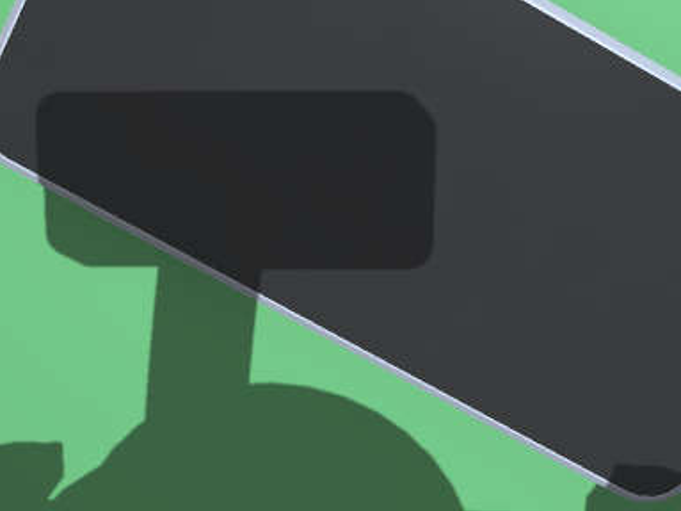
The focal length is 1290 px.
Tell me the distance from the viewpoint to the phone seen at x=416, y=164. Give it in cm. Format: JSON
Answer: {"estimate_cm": 22.4}
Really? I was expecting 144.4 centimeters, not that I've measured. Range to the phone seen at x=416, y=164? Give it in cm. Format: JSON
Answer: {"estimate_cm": 22.4}
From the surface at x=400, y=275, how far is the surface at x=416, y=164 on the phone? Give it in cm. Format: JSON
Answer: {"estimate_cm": 2}
